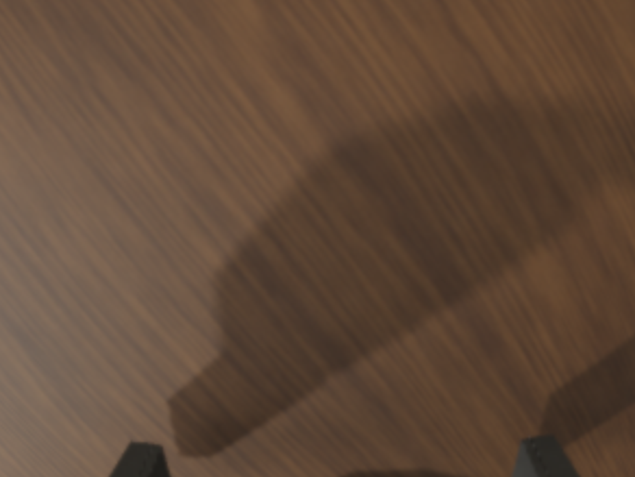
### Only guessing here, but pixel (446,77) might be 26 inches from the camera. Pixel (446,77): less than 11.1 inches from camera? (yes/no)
Yes.

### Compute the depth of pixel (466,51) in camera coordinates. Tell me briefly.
Around 3 inches.

